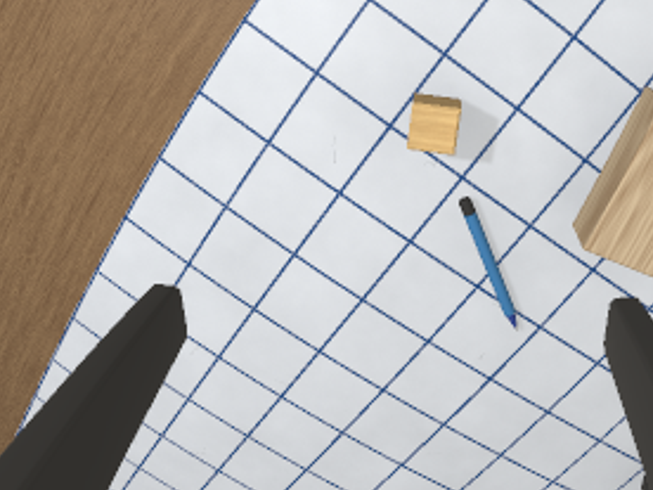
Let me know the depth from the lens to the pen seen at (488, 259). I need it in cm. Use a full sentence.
The z-distance from the camera to the pen seen at (488, 259) is 42.1 centimetres.

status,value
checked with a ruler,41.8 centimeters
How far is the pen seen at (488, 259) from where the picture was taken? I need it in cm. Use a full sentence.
The pen seen at (488, 259) has a depth from the camera of 41.8 centimetres.

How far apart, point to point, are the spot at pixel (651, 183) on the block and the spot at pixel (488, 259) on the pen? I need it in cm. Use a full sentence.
The Euclidean distance from the spot at pixel (651, 183) on the block to the spot at pixel (488, 259) on the pen measures 11.6 centimetres.

